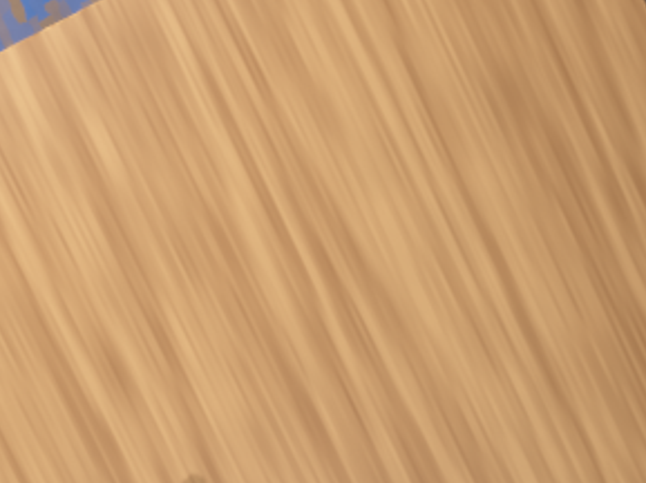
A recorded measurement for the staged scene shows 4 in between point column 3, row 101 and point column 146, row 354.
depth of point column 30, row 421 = 9 in.
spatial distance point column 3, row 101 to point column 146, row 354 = 4 in.
